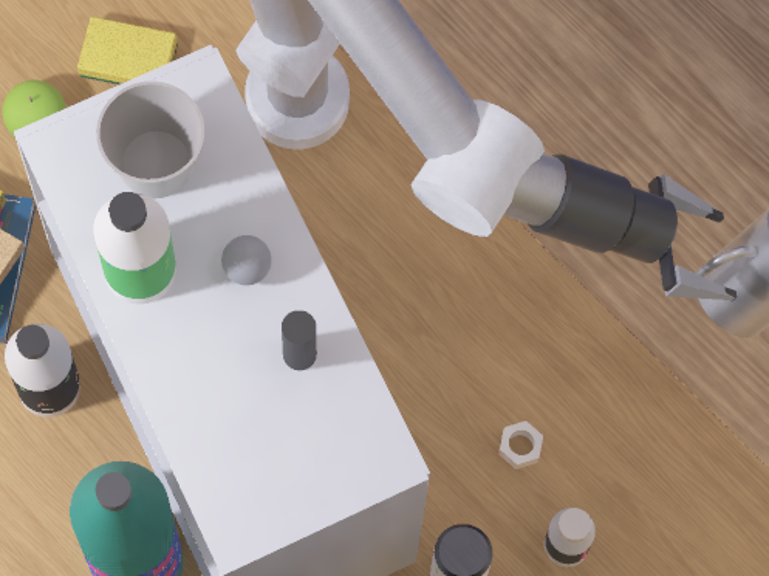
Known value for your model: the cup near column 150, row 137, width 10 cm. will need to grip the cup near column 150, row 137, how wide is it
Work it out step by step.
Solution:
Actual span = 10.0 cm (your figure)
There's nothing to calculate: the width is 10.0 cm.
